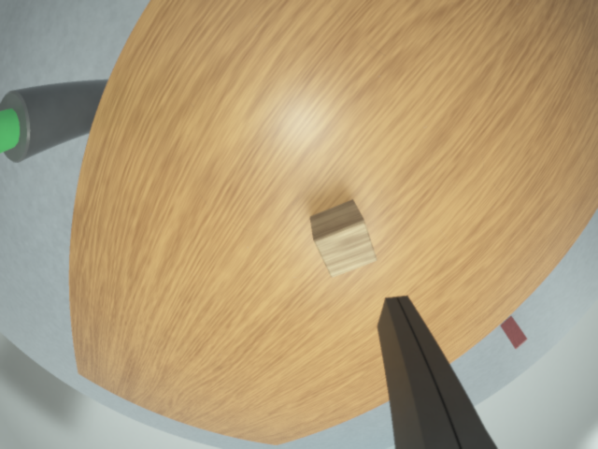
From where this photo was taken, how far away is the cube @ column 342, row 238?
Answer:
8 in
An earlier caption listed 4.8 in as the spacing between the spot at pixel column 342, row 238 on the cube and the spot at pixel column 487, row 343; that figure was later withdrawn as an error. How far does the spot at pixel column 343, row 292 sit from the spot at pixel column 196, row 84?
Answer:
10.3 in
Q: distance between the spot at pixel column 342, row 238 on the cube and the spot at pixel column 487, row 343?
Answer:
94.2 in
